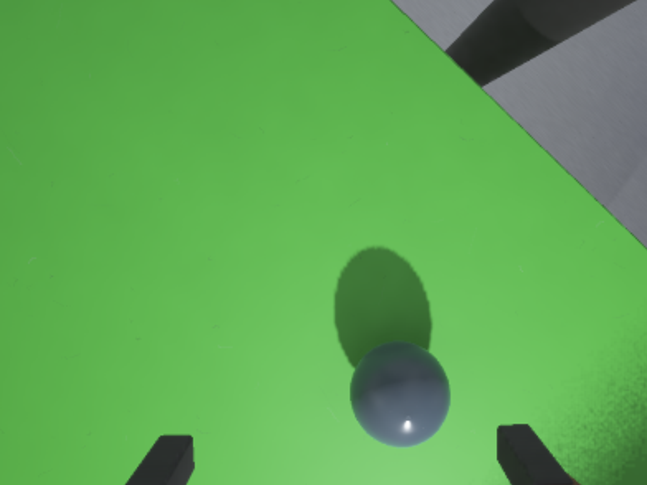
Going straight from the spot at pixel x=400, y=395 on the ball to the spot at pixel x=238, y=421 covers 14.8 cm.
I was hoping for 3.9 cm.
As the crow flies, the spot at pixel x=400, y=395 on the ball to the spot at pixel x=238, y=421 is 14.8 cm.
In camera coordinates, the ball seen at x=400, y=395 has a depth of 30.3 cm.
